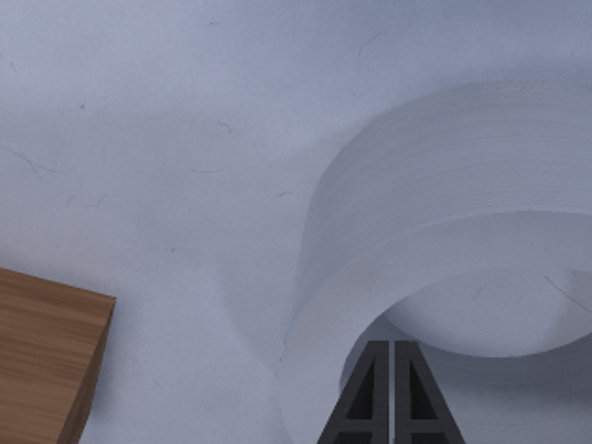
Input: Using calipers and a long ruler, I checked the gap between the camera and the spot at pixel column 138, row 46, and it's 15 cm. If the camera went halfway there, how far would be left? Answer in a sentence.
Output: Going by the figure you gave, it's 7.5 cm.
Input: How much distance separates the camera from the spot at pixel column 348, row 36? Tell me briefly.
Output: 14.4 cm.
